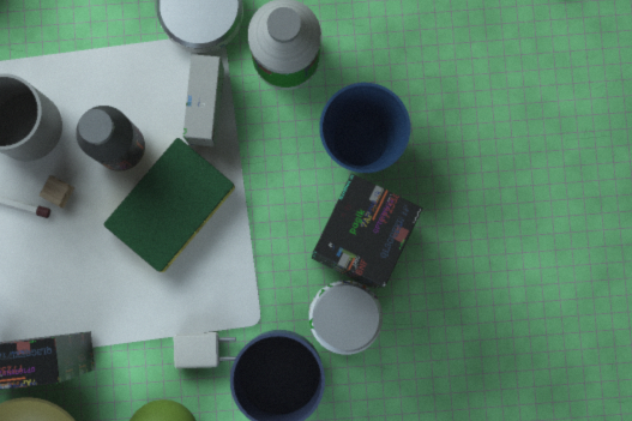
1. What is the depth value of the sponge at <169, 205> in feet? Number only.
4.2
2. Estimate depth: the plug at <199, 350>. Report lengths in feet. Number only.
4.2
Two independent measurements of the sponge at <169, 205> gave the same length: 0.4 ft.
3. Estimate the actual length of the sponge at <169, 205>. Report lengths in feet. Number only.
0.4
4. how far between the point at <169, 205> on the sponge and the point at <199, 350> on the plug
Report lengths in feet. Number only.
0.5
